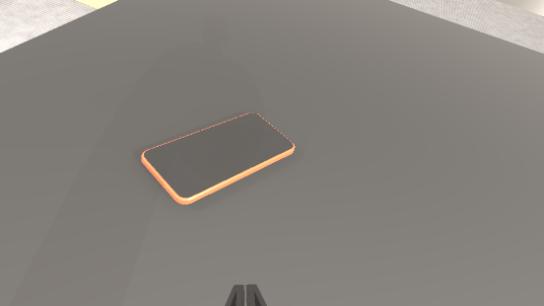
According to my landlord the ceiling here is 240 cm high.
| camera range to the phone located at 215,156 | 40 cm. |
